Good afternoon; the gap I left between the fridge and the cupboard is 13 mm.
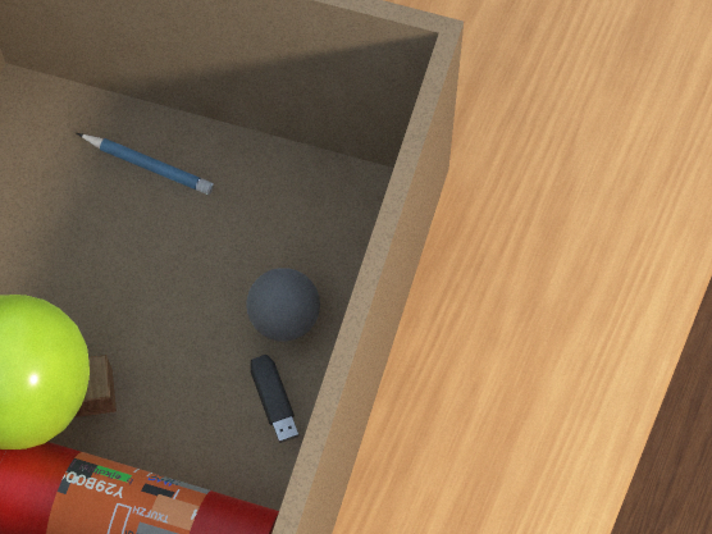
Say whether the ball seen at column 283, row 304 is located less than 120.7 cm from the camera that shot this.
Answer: yes
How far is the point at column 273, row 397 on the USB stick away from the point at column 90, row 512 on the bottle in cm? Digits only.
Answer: 13.5
